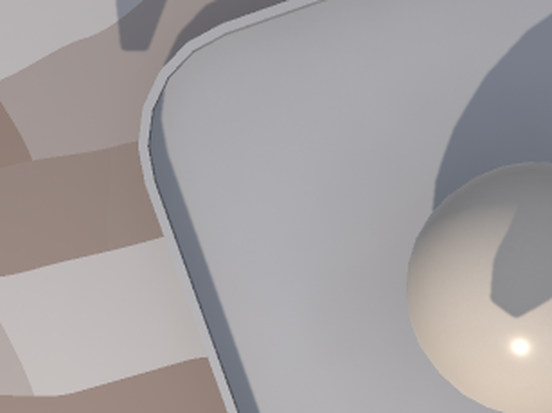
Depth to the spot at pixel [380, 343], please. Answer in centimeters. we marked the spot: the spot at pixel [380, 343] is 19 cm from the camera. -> 19 cm
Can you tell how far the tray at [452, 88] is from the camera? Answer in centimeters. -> 18.5 cm
